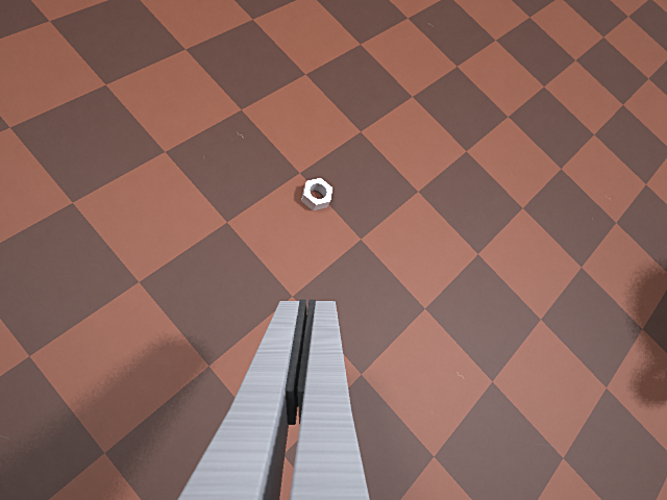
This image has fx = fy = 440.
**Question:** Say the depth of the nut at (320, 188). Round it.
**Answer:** Approx. 21 cm

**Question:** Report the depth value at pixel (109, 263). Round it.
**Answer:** Approx. 18 cm

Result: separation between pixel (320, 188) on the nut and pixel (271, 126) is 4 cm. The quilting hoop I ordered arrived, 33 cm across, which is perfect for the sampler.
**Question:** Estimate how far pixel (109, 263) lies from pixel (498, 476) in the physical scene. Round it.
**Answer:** Approx. 17 cm

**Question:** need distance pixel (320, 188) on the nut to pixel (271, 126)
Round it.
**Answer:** 4 cm

